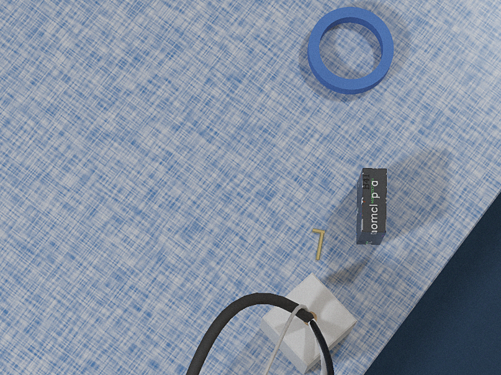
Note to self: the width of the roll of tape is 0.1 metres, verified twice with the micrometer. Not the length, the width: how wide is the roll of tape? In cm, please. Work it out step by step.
Real size = 10.0 cm, as given
So the width is 10.0 cm.
